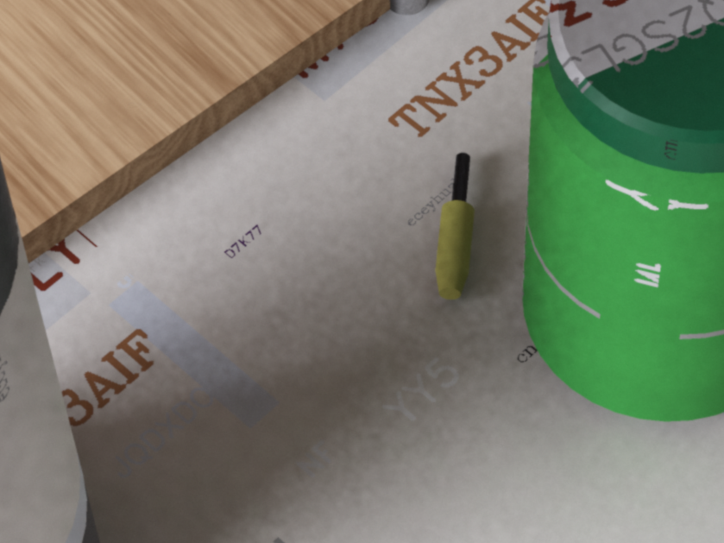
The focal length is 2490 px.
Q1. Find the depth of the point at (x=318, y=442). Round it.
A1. The distance between the lens and the point at (x=318, y=442) is 25 inches.

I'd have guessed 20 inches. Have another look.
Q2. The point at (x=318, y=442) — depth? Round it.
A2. The point at (x=318, y=442) is at a depth of 25 inches.

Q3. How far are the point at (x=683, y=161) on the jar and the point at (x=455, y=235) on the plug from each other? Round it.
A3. In the real scene, the point at (x=683, y=161) on the jar and the point at (x=455, y=235) on the plug are separated by 5 inches, point to point.

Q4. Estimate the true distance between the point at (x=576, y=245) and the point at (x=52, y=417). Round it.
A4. From the point at (x=576, y=245) to the point at (x=52, y=417) it is 5 inches.

